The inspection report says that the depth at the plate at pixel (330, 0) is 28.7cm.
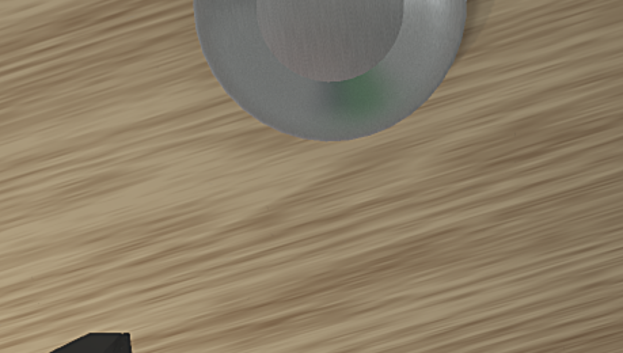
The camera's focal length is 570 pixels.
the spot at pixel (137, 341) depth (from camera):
36.1cm
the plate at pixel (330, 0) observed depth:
28.7cm
